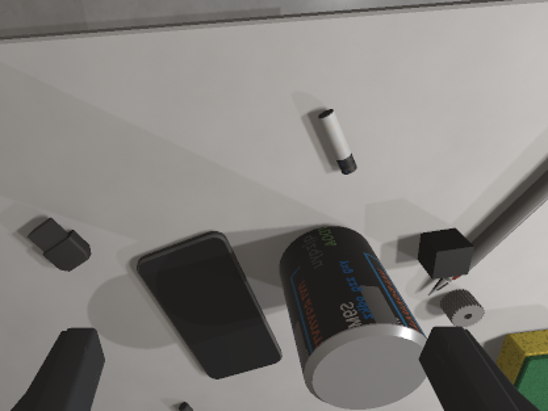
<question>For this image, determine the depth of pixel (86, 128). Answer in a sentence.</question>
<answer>Along the camera's viewing axis, pixel (86, 128) is 24.2 centimeters out.</answer>
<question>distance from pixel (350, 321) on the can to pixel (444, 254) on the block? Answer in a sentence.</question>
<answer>The distance from pixel (350, 321) on the can to pixel (444, 254) on the block is 11.9 centimeters.</answer>
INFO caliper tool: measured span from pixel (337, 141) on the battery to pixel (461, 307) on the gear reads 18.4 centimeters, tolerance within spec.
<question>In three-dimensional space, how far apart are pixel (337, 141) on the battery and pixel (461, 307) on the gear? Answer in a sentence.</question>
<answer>Taking depth into account, pixel (337, 141) on the battery and pixel (461, 307) on the gear are 18.4 centimeters apart.</answer>
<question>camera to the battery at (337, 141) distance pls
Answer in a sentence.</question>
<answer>The battery at (337, 141) sits 26.2 centimeters from the camera.</answer>
